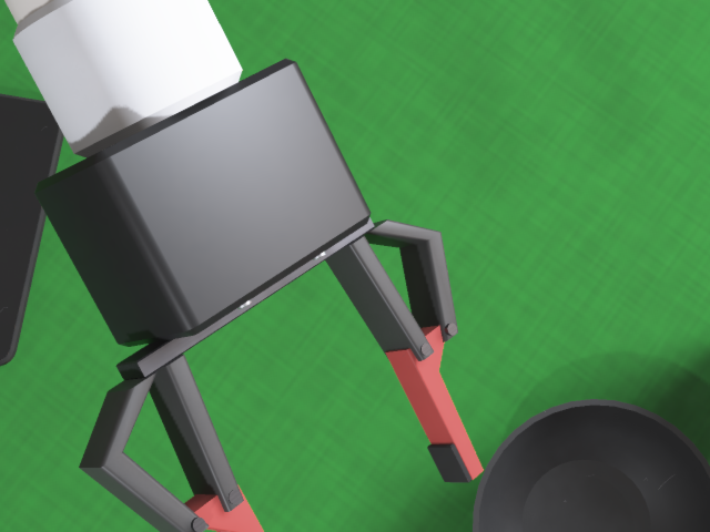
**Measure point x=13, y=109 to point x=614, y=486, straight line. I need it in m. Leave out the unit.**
0.385

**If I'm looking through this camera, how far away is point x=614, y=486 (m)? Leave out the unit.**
0.632

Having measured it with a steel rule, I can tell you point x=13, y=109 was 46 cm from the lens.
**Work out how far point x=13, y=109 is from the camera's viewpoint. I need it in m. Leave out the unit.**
0.46

